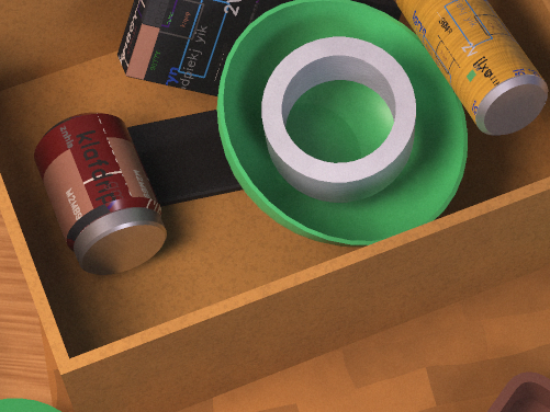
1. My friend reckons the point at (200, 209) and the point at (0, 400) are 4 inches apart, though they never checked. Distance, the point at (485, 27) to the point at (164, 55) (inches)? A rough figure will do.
Somewhere around 9 inches.
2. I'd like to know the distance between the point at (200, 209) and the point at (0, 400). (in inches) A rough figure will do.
approx 8 inches
